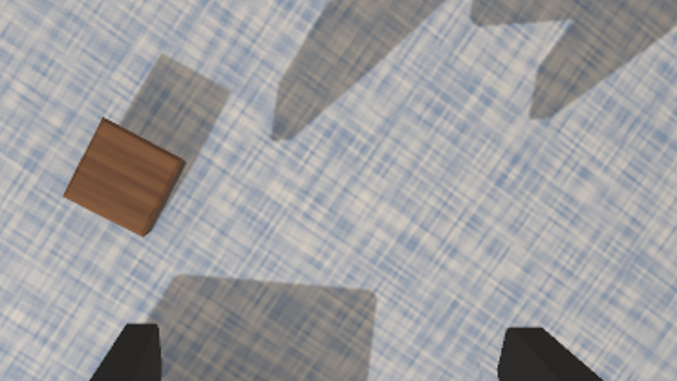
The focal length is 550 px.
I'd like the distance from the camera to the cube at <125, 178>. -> 12.4 cm, roughly.
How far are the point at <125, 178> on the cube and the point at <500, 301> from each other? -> Somewhere around 11.3 cm.
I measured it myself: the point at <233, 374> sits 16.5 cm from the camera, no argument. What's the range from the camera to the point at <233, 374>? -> Based on your figure, 16.5 cm.
